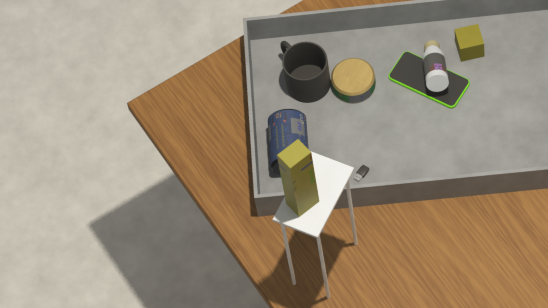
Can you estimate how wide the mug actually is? Around 9 cm.
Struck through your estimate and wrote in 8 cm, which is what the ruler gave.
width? 8 cm.
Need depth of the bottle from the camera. Around 427 cm.
